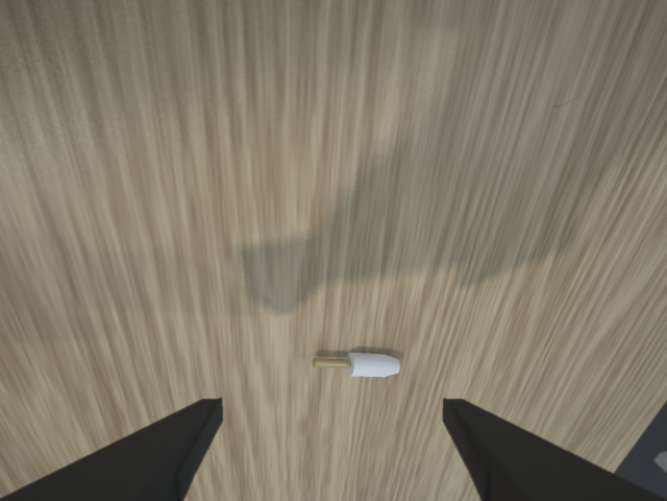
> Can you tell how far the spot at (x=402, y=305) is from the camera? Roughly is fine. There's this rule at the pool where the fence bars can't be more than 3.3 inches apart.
Approx. 6 inches.
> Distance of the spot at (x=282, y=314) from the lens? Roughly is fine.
Approx. 6 inches.
